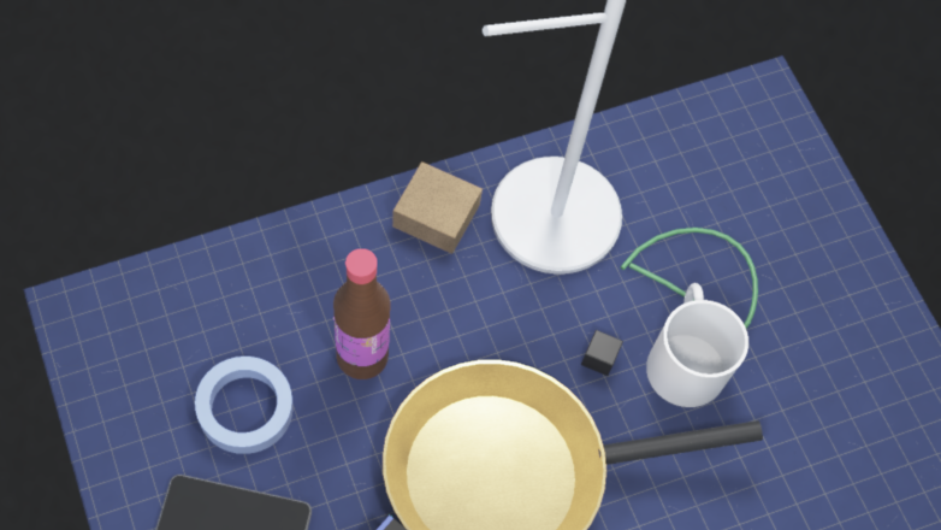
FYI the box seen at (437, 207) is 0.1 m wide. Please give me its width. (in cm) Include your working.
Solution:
Actual size: about 10.0 cm (from the question)
So the width is 10.0 cm.
